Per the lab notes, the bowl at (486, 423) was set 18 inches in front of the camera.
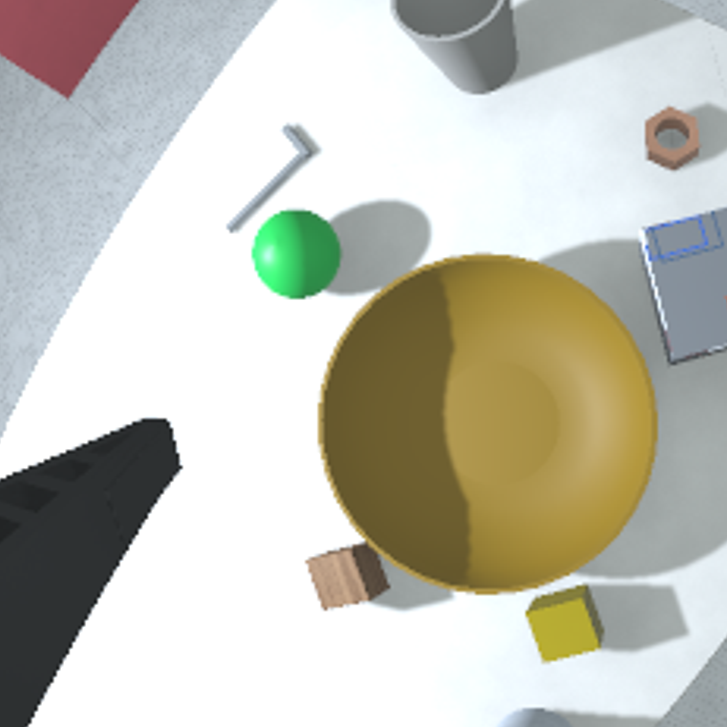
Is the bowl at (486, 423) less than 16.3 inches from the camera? no
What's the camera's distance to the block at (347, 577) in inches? 17.9 inches
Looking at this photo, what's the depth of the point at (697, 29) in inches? 16.2 inches
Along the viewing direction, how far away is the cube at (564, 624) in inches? 15.6 inches
